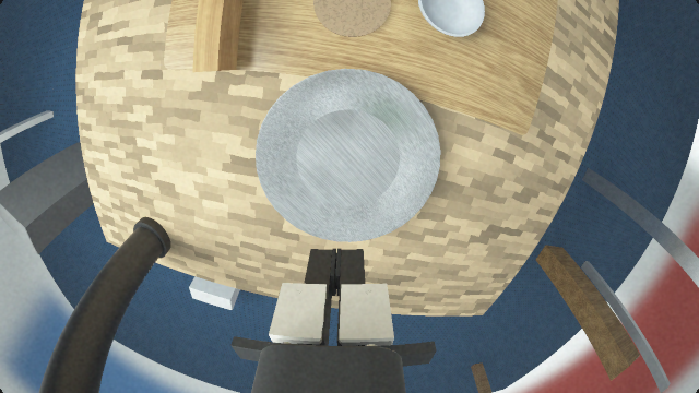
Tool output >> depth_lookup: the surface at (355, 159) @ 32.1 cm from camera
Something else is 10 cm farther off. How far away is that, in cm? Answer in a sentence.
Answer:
That would be 42.1 cm.
